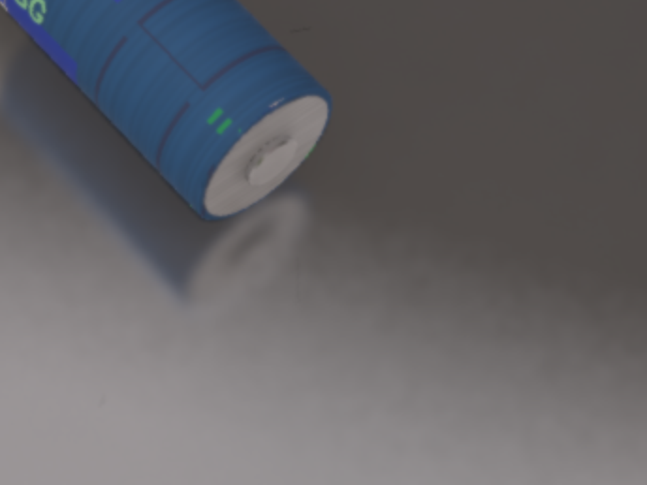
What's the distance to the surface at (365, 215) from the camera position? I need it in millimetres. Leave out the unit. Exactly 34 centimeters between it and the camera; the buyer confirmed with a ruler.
340
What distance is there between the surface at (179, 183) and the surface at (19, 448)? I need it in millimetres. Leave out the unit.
37
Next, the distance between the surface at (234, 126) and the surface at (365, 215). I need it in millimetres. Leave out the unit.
27
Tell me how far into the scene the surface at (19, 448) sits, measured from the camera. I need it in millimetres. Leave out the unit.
316
